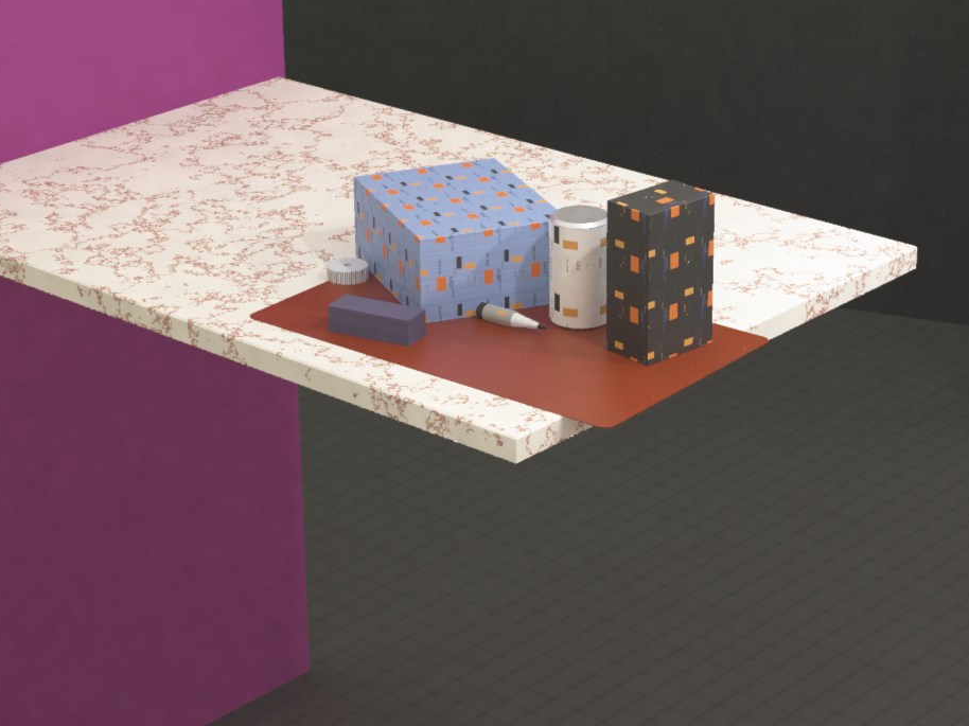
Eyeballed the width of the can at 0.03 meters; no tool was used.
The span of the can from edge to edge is 0.06 meters.
